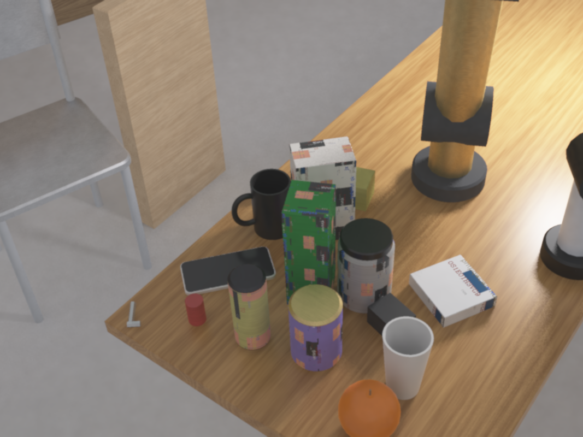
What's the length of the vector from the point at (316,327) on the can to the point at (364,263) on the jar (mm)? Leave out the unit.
128
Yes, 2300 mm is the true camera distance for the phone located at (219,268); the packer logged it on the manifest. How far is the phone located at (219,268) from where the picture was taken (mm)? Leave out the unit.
2300
